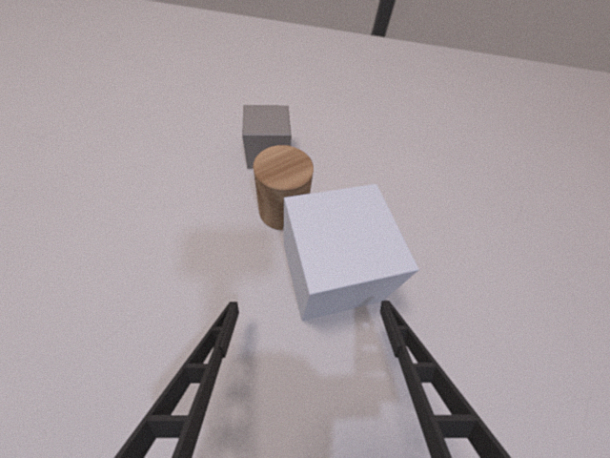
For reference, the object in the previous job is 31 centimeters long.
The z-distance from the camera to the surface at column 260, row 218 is 22 centimeters.
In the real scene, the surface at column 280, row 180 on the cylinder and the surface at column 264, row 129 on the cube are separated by 7 centimeters, point to point.
